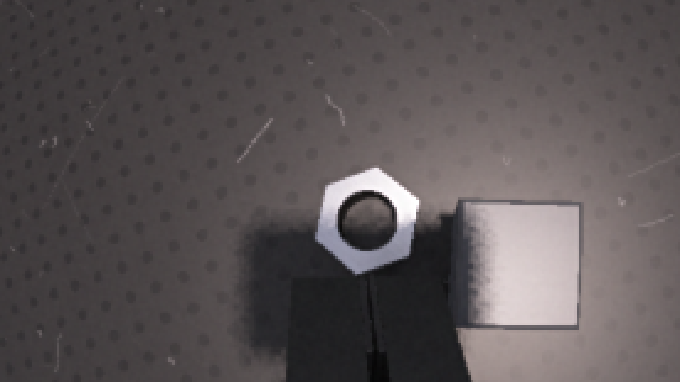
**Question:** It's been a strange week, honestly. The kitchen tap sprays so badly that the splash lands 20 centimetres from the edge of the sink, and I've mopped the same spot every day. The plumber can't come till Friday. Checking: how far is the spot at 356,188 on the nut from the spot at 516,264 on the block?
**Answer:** 4.9 centimetres.

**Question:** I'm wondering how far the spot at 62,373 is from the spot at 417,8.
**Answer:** 17.6 centimetres.

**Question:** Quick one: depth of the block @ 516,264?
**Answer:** 11.9 centimetres.

